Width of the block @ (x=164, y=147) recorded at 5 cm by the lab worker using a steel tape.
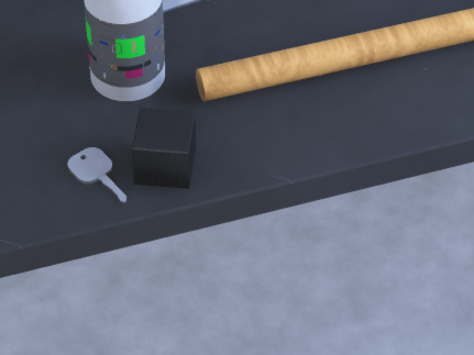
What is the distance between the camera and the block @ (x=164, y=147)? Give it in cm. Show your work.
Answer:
Actual size = 5.0 cm (your figure)
Edge pixels: (132, 145), (195, 150)
Apparent size = √((195 - 132)² + (150 - 145)²) = 63 px
Focal length ≈ 1480 px
Distance from the camera = focal length · actual size / apparent size = 1480 · 5.0 / 63 = 117.5 cm
